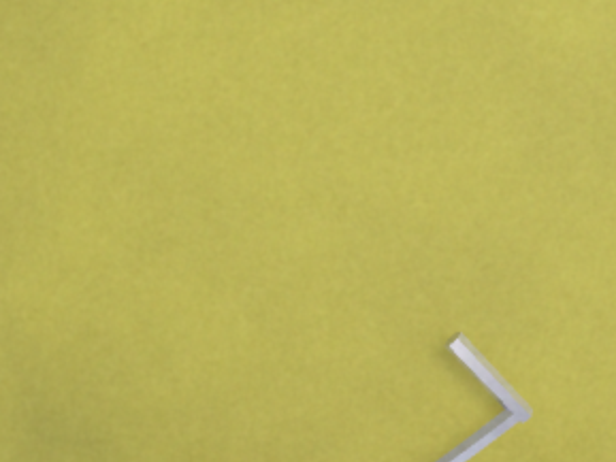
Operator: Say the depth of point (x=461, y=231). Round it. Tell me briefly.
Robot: That's 3 inches.
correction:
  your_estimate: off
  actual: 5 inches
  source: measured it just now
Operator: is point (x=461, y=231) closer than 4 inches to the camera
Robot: no
